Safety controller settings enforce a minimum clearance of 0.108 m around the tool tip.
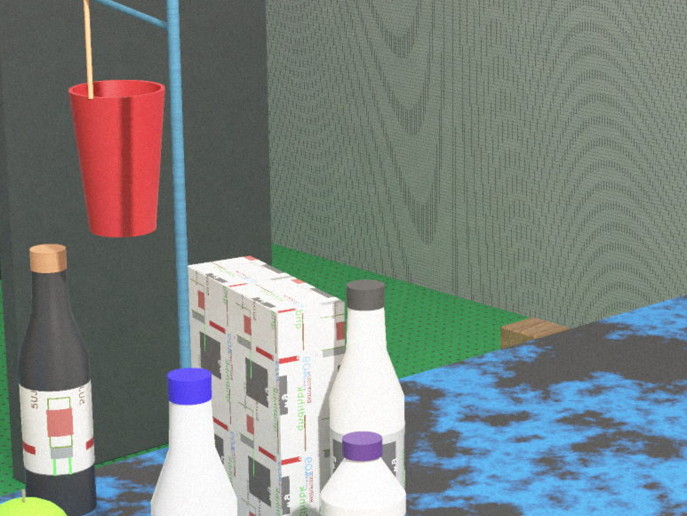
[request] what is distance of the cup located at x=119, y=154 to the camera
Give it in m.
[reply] 1.68
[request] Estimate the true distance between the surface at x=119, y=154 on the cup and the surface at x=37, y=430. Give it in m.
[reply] 0.28
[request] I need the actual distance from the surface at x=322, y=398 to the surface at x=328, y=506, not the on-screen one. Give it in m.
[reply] 0.16
